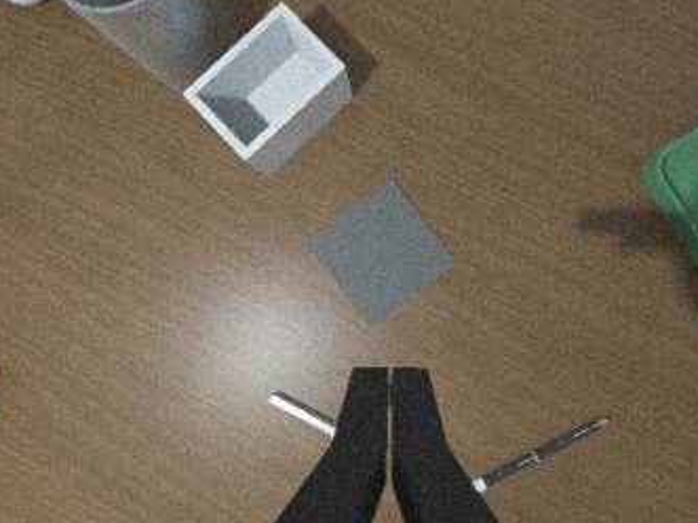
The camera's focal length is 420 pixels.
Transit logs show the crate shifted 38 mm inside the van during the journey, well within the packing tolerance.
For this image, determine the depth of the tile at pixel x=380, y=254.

The tile at pixel x=380, y=254 sits 335 mm from the camera.

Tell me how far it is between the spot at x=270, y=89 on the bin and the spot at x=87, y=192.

The straight-line distance between the spot at x=270, y=89 on the bin and the spot at x=87, y=192 is 176 mm.

